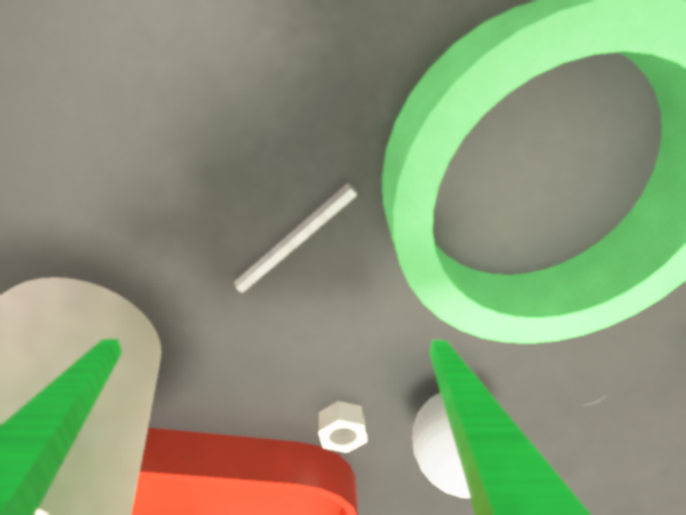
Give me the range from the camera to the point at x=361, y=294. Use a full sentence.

Along the camera's viewing axis, the point at x=361, y=294 is 6.2 inches out.

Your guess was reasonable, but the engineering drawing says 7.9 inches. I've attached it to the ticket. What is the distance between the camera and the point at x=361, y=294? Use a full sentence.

Seen from the camera, the point at x=361, y=294 lies at a depth of 7.9 inches.

